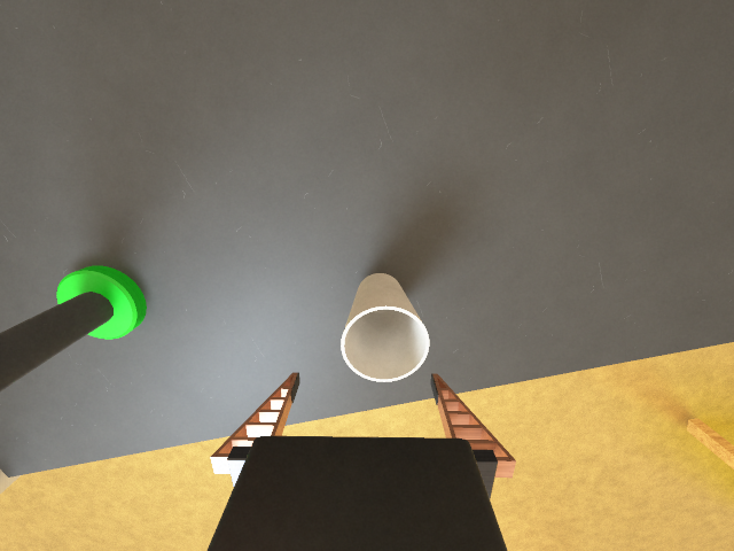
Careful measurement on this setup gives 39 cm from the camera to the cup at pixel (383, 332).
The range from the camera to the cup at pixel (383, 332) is 39 cm.
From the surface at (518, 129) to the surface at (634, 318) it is 32.9 cm.
